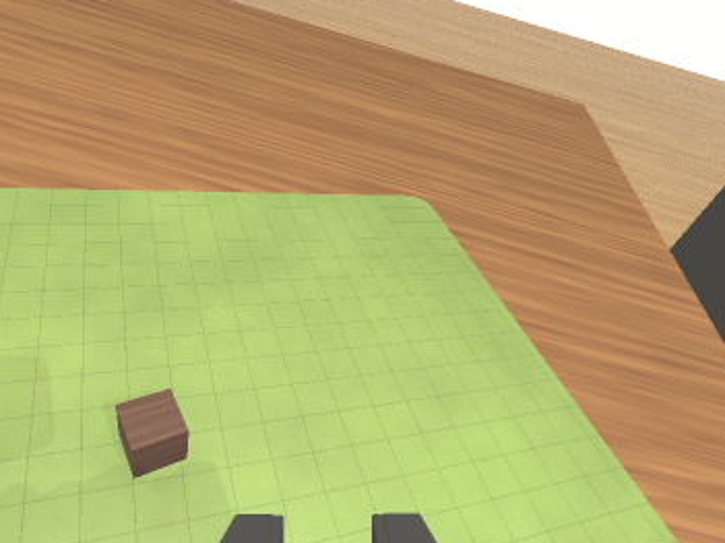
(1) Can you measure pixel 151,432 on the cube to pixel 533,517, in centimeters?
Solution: 14.2
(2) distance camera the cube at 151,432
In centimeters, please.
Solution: 15.4
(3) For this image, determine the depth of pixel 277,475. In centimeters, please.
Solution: 17.4
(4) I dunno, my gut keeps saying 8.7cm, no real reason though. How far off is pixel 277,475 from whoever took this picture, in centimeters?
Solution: 17.4
